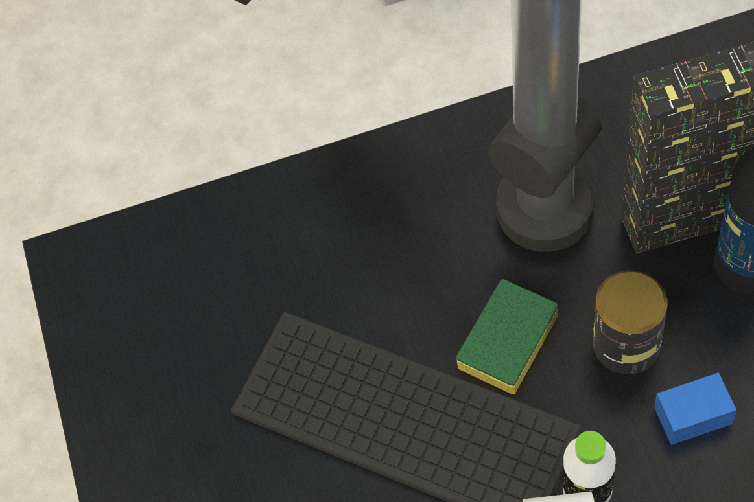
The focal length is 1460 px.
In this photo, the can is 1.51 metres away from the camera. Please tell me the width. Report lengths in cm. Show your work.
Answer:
Depth = 151.0 cm (from the question)
Opposite edges: (594, 316), (663, 327)
Size in the image = sqrt((663 - 594)^2 + (327 - 316)^2) = 70 px
True size = depth * size in the image / focal length = 151.0 * 70 / 1460 = 7.2 cm
